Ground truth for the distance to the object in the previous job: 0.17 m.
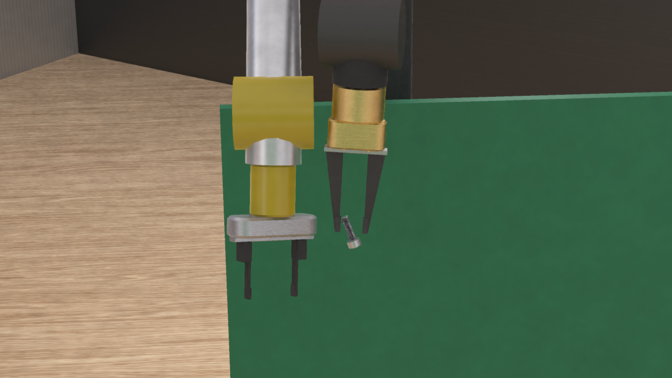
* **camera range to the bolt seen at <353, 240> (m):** 2.07
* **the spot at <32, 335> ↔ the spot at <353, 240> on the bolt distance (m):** 2.63
